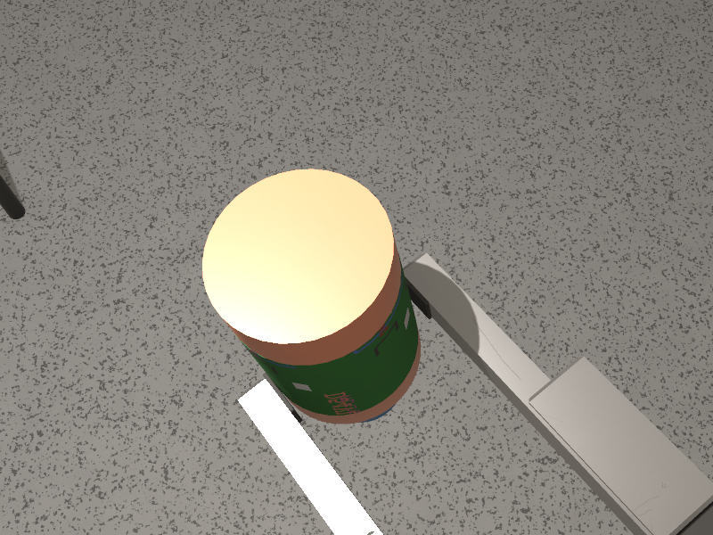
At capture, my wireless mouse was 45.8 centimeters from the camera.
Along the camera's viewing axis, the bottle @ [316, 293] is 18.9 centimeters out.
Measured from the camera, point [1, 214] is 135.9 centimeters away.
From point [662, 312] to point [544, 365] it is 22 centimeters.
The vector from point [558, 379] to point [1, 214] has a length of 132.5 centimeters.
